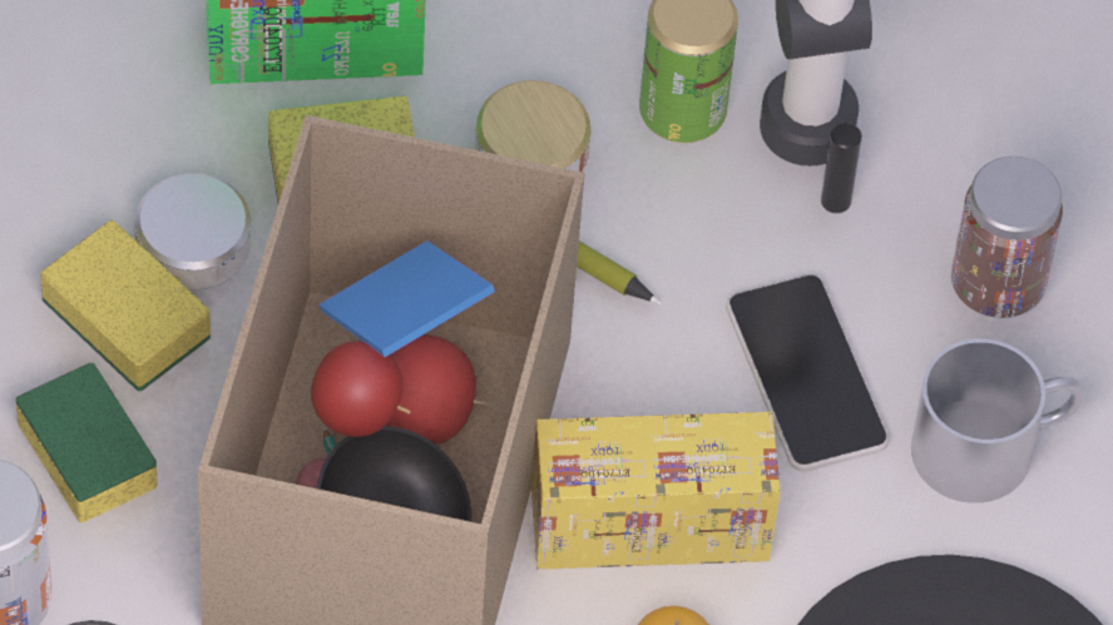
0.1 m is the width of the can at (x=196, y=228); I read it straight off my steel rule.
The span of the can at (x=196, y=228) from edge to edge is 0.1 m.
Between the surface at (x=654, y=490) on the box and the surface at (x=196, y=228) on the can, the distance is 0.5 m.
